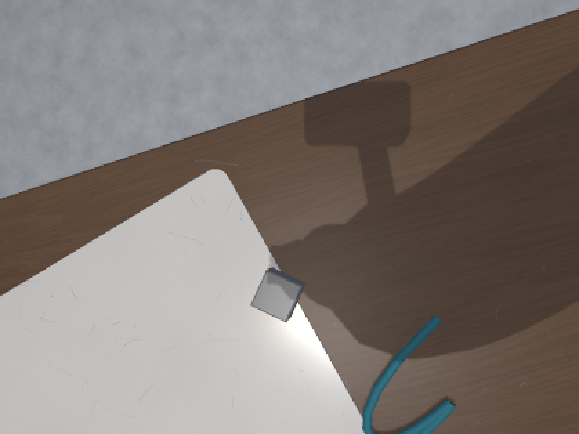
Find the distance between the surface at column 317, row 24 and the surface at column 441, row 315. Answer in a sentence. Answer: The vector from the surface at column 317, row 24 to the surface at column 441, row 315 has a length of 1142 mm.
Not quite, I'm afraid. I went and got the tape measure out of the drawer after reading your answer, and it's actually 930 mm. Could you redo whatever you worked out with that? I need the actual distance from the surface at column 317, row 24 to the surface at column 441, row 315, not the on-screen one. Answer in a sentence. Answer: A string stretched from the surface at column 317, row 24 to the surface at column 441, row 315 would measure 930 mm.
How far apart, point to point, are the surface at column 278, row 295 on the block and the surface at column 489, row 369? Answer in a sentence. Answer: A straight line from the surface at column 278, row 295 on the block to the surface at column 489, row 369 would be 118 mm long.
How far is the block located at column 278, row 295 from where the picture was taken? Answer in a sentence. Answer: The camera sees the block located at column 278, row 295 at a depth of 225 mm.
